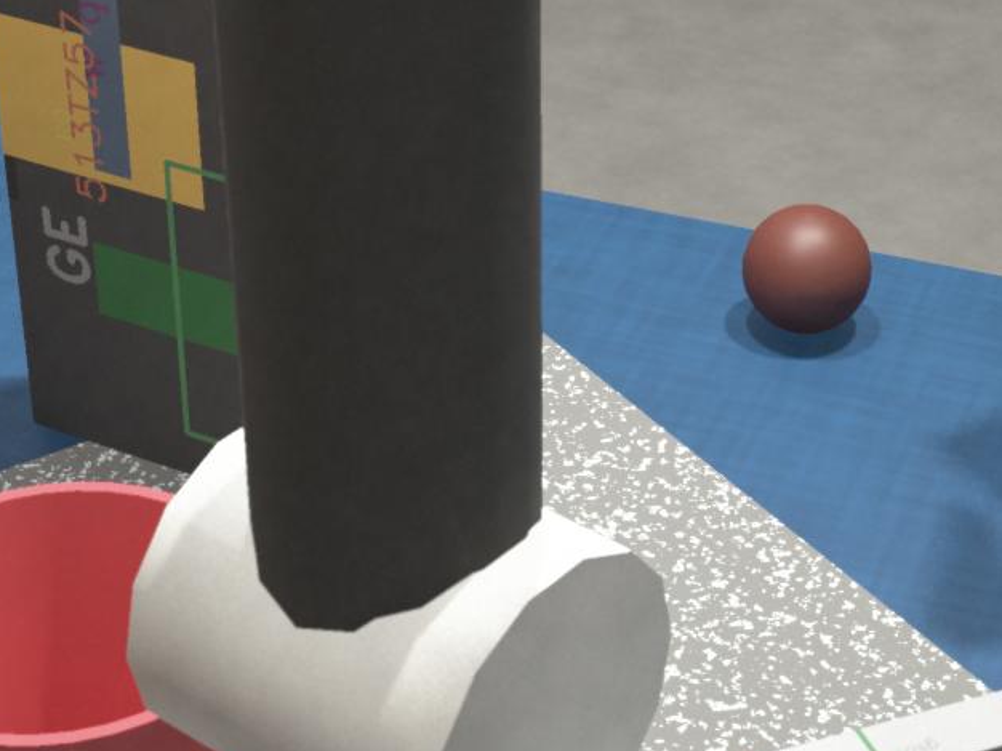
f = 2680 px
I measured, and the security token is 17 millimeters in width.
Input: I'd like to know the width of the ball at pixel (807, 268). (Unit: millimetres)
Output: 39
